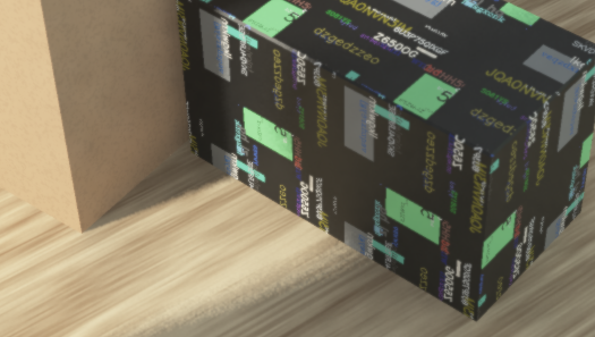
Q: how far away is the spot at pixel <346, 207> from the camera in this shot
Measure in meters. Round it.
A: 0.5
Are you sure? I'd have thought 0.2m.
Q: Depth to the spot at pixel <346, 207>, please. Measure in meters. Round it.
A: 0.5
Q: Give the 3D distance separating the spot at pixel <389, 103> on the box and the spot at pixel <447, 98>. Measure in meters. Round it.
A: 0.02
